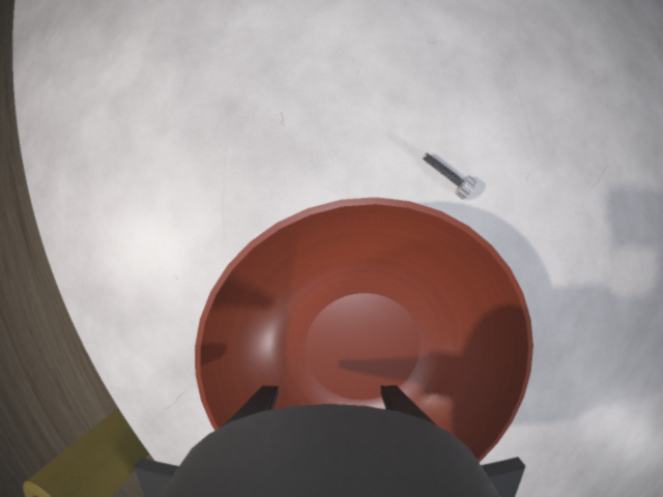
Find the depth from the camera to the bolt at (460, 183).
~7.1 inches.
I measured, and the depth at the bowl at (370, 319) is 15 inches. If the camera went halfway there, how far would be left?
7.5 inches.
